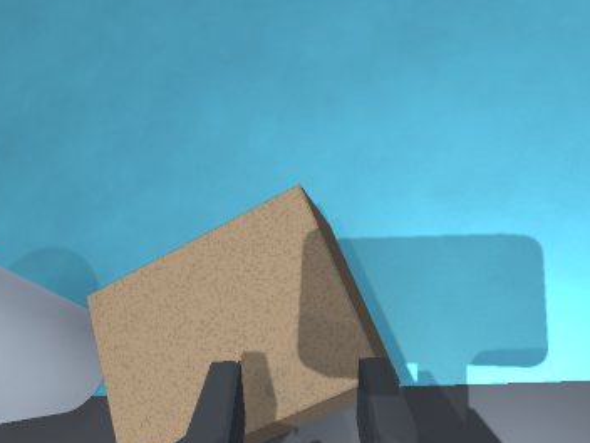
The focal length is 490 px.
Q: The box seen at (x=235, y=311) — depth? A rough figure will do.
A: approximately 16 centimetres
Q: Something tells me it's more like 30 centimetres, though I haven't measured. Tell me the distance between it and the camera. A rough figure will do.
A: approximately 16 centimetres
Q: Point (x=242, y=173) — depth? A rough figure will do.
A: approximately 23 centimetres
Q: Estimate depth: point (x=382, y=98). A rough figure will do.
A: approximately 22 centimetres
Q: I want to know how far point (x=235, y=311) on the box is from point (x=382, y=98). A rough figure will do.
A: approximately 12 centimetres
